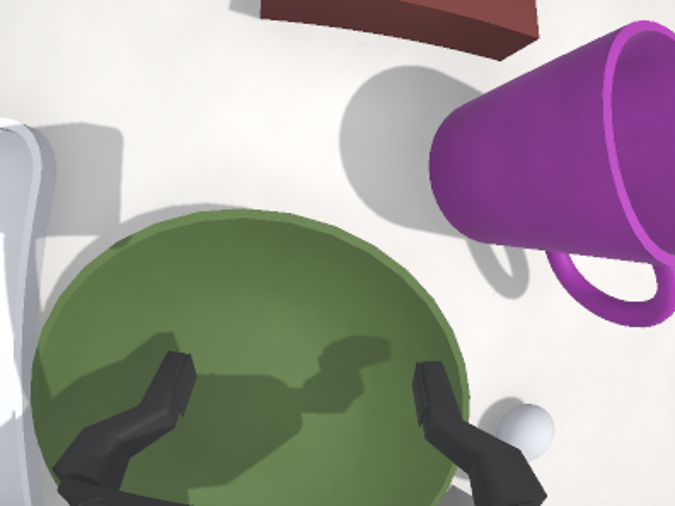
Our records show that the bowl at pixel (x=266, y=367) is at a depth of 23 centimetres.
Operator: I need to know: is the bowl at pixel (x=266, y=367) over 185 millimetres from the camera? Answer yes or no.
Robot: yes
